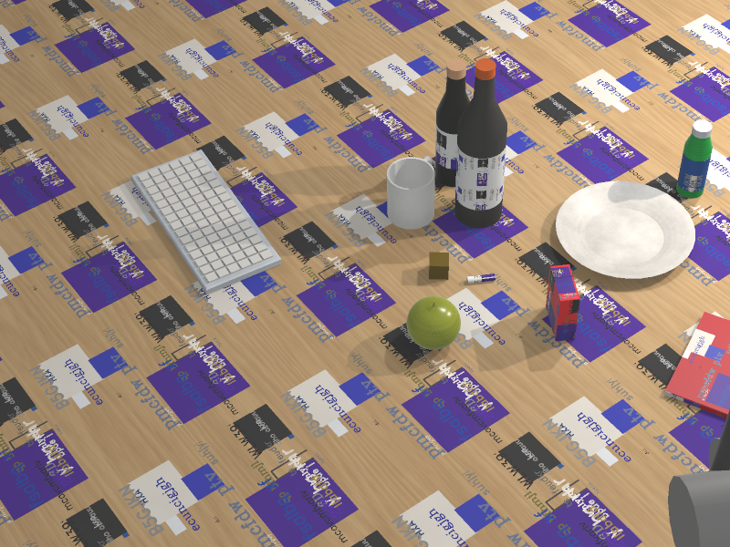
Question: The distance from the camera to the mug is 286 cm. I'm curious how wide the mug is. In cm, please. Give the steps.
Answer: Distance from the camera ≈ 286.0 cm (your figure)
Opposite edges: (387, 192), (433, 192)
Size in the image = 433 - 387 = 46 px
Focal length ≈ 1380 px
Real size = distance from the camera * size in the image / focal length = 286.0 * 46 / 1380 = 9.5 cm
